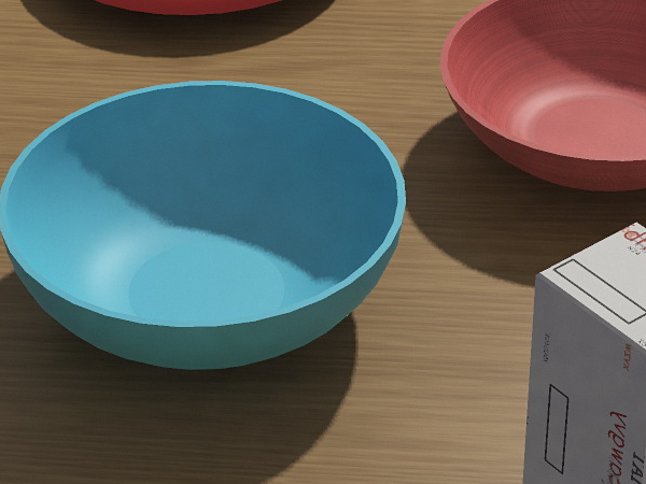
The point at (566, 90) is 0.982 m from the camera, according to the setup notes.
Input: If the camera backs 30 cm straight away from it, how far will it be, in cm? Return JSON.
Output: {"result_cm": 128.2}
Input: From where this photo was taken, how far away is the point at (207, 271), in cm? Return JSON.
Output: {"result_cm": 88.6}
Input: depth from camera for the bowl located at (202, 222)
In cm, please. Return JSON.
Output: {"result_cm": 90.9}
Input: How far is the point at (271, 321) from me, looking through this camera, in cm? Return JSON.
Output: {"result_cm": 79.4}
